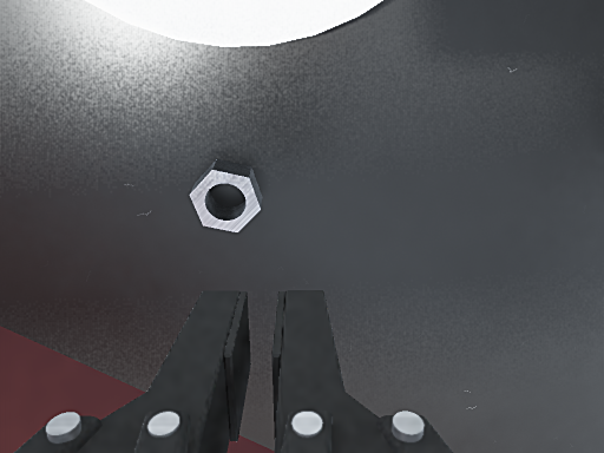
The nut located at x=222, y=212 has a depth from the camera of 188 mm.
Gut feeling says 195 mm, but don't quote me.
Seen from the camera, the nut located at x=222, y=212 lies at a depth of 188 mm.
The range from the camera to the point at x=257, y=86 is 171 mm.
